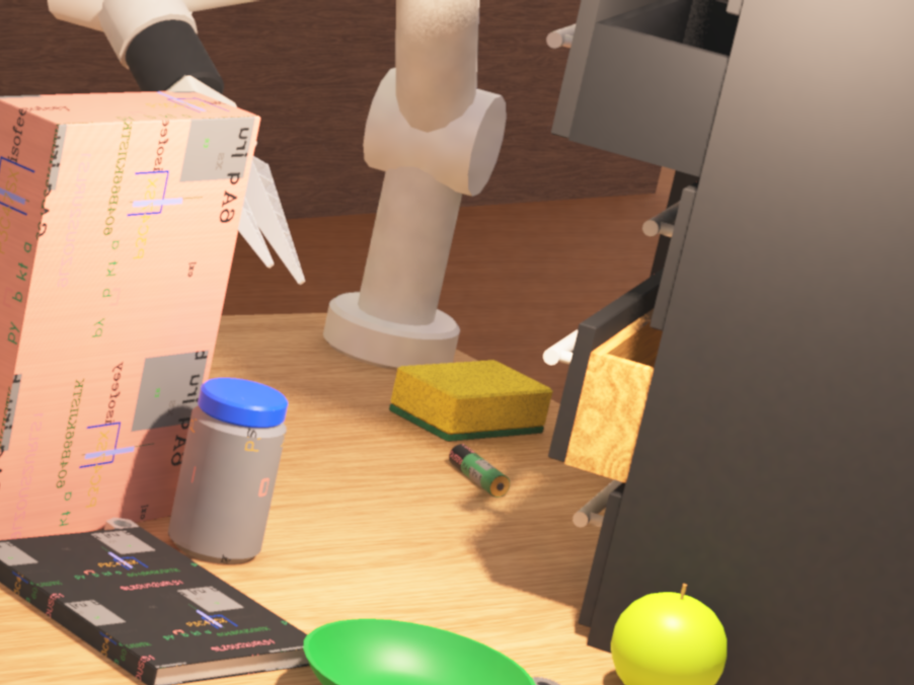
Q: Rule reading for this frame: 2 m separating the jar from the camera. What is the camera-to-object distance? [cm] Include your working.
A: Distance from the camera = 200.0 cm (your figure)
Answer: 200.0 cm
